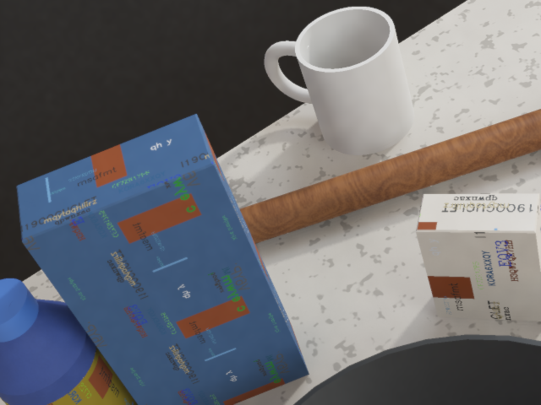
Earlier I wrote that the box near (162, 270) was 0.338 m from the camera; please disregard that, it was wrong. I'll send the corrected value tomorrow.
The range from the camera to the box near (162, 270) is 0.469 m.
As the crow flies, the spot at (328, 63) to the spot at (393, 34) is 0.07 m.
